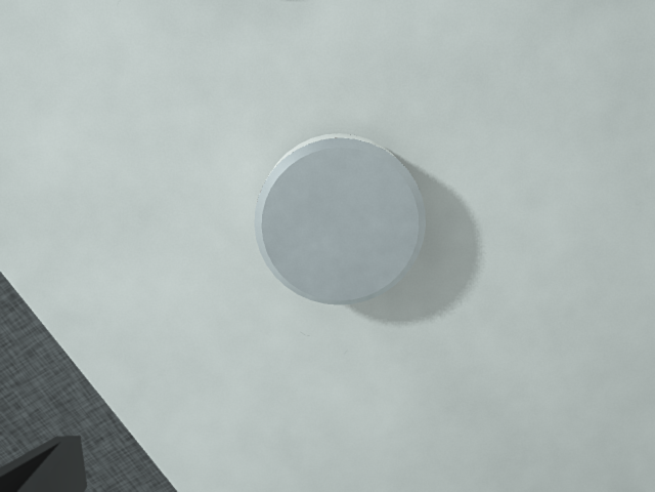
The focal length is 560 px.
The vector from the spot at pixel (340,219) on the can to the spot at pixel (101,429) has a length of 125.5 cm.
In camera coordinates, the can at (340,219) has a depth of 27.3 cm.
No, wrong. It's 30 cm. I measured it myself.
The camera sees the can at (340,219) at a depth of 30 cm.
